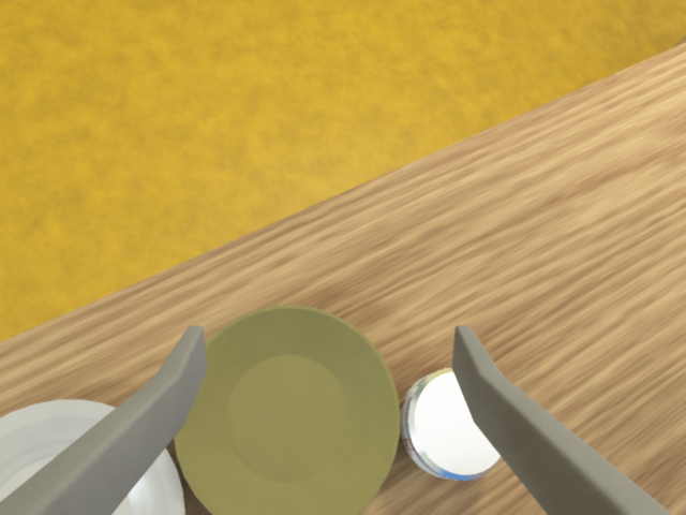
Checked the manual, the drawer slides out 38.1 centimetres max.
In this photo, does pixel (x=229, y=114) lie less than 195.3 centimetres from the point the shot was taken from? yes
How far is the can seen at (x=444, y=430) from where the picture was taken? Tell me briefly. Somewhere near 41.4 centimetres.
